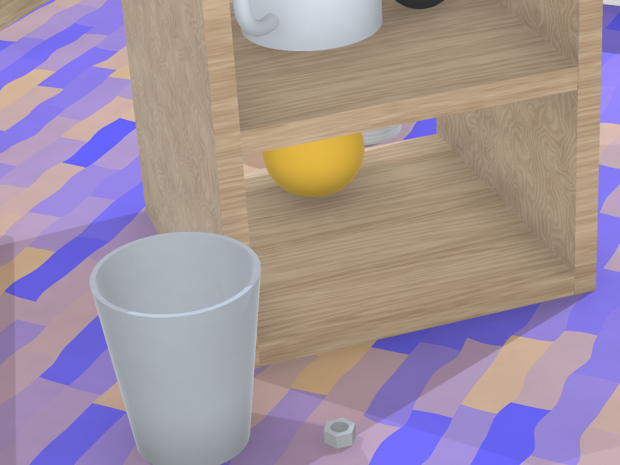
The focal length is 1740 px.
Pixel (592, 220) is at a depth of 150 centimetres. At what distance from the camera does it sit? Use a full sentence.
Pixel (592, 220) is at a depth of 150 centimetres.
